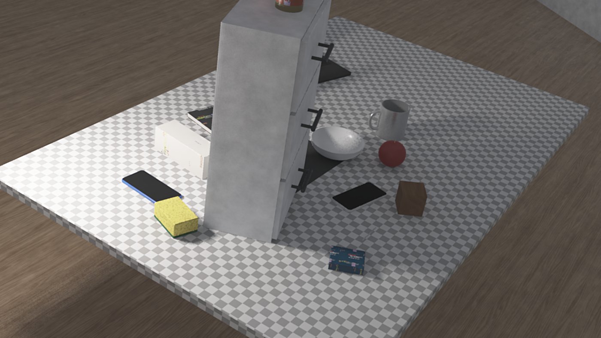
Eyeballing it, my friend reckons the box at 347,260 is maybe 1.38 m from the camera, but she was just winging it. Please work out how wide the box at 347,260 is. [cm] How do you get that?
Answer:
Depth ≈ 176.9 cm
Edges: (329, 257), (364, 263)
Apparent size = √((364 − 329)² + (263 − 257)²) = 36 px
Focal length ≈ 780 px
Actual size = depth × apparent size / focal length = 176.9 × 36 / 780 = 8.2 cm
